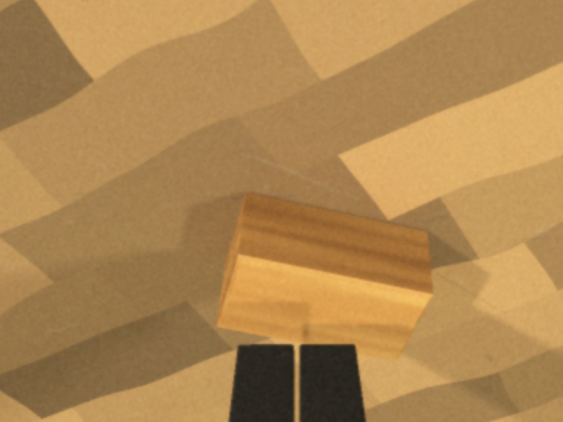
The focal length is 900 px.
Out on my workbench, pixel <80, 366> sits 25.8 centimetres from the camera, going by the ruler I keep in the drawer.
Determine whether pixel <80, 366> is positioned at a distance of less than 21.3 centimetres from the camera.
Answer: No.
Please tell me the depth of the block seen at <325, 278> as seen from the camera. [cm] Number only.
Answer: 19.7
